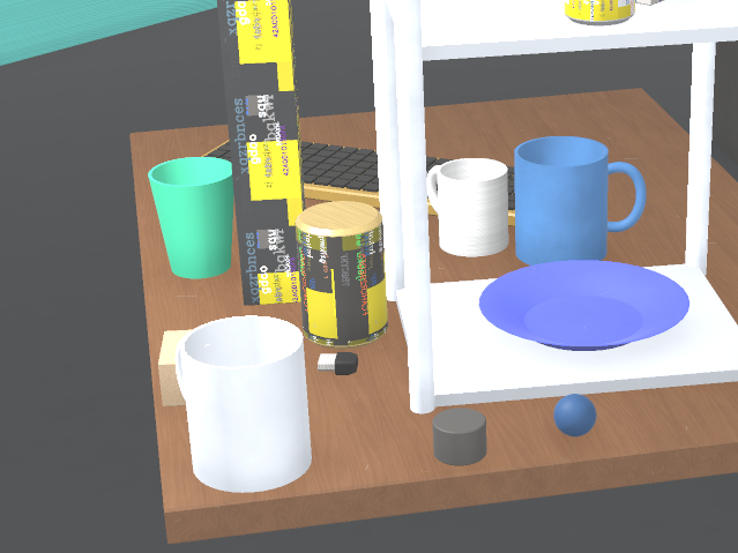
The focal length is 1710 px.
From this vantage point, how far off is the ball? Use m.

1.29

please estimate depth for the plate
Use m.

1.5

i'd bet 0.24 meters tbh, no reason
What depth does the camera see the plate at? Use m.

1.5

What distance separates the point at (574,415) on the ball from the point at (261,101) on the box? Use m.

0.41

